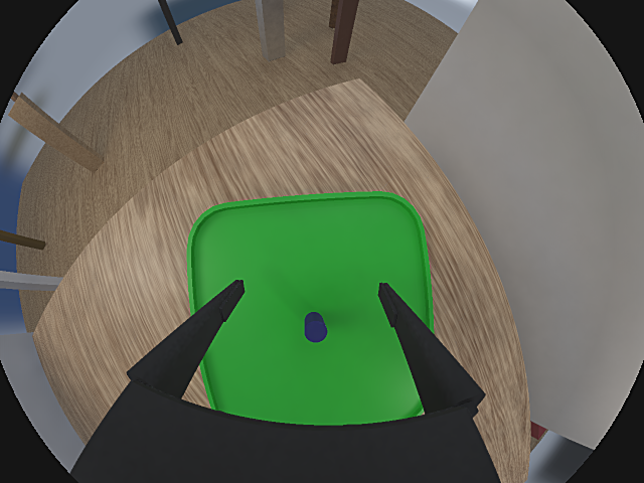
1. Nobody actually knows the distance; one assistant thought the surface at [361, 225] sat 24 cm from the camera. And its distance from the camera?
22.9 cm
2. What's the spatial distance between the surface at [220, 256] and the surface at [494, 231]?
63.6 cm
